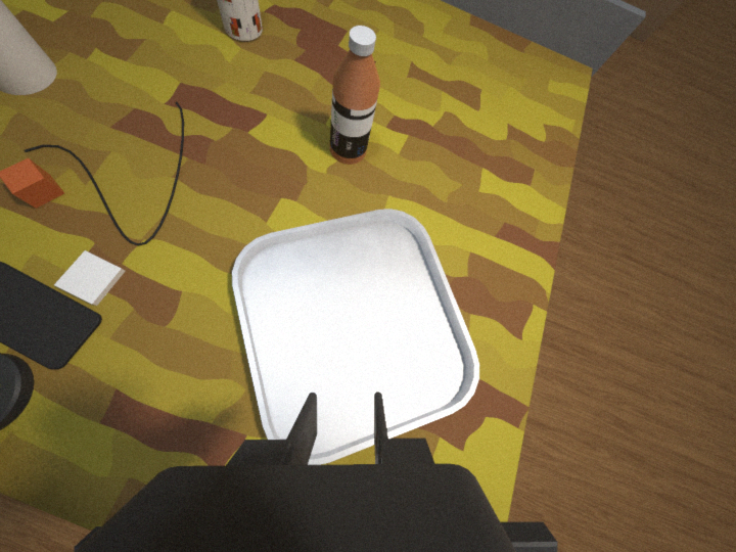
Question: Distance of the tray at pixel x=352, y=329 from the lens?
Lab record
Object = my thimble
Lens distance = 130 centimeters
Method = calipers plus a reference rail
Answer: 43.2 centimeters

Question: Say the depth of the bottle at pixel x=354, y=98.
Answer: 39.7 centimeters

